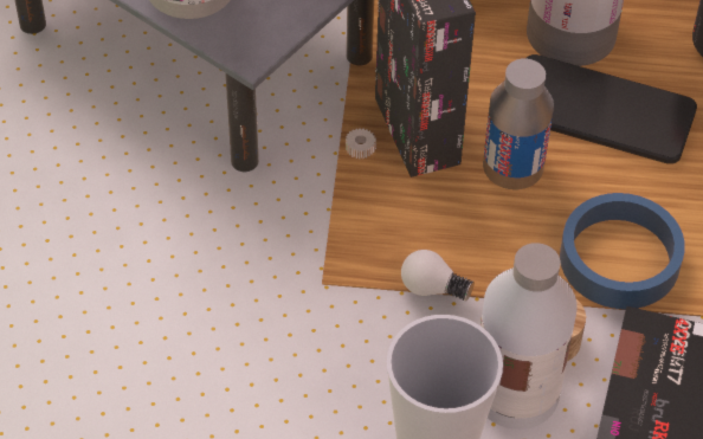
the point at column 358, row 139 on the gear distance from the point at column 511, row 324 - 29 cm
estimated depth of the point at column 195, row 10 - 133 cm
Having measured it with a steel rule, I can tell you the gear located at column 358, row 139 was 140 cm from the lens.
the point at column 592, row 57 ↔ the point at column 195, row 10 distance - 34 cm
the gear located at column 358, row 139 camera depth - 140 cm
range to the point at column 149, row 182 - 138 cm
